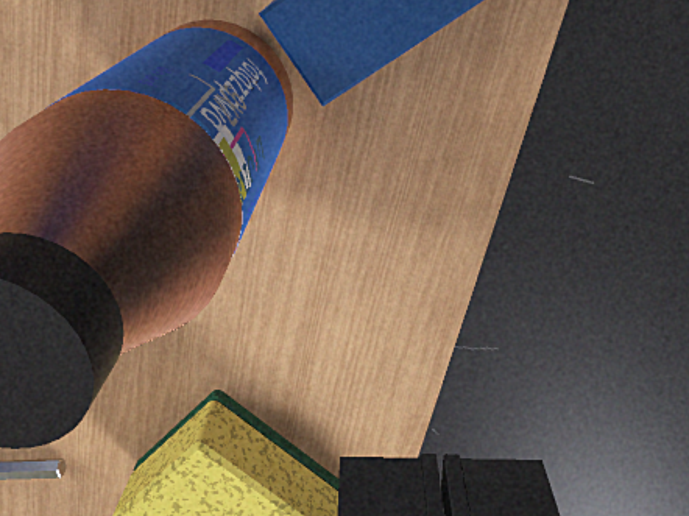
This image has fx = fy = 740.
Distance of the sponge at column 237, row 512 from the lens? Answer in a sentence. The distance from the camera to the sponge at column 237, row 512 is 271 millimeters.
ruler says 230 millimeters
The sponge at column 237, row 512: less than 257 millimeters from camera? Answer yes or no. Yes.
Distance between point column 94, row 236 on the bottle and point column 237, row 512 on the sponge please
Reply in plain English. Straight-line distance, point column 94, row 236 on the bottle to point column 237, row 512 on the sponge: 154 millimeters.
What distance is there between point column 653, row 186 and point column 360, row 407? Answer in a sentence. The segment joining point column 653, row 186 and point column 360, row 407 has a length of 113 millimeters.
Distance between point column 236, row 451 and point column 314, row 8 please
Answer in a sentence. The segment joining point column 236, row 451 and point column 314, row 8 has a length of 134 millimeters.
